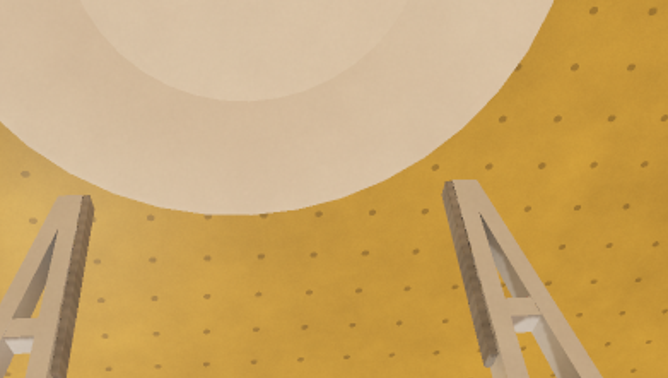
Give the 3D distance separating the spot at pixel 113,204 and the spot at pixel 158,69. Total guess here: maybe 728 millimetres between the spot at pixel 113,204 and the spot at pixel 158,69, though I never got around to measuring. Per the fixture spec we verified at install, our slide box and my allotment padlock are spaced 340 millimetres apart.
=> 71 millimetres
